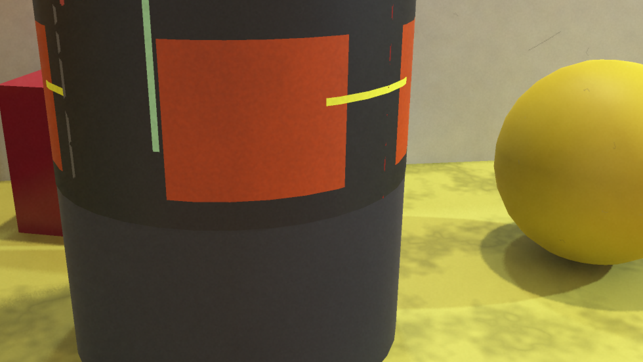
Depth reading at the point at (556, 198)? Approx. 174 mm
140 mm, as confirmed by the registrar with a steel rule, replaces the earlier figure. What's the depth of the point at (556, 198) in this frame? 140 mm
